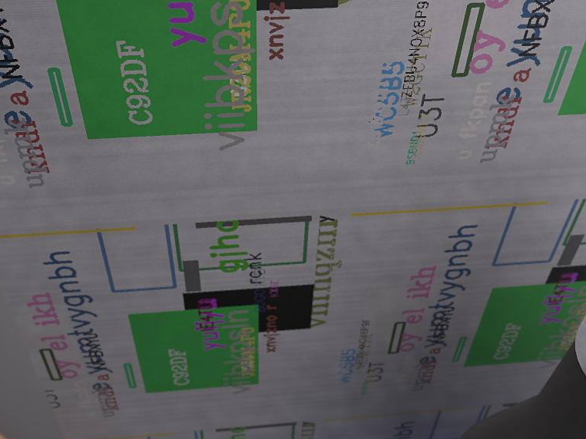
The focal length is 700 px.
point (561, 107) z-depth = 185 mm
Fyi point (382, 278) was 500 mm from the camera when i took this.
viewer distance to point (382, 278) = 500 mm
